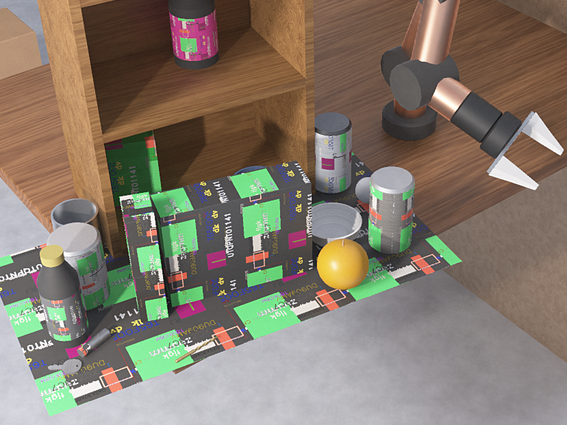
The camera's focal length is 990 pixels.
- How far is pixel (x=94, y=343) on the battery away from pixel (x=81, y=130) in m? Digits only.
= 0.3
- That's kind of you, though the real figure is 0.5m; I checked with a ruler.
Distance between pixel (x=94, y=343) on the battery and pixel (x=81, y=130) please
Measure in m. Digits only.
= 0.5
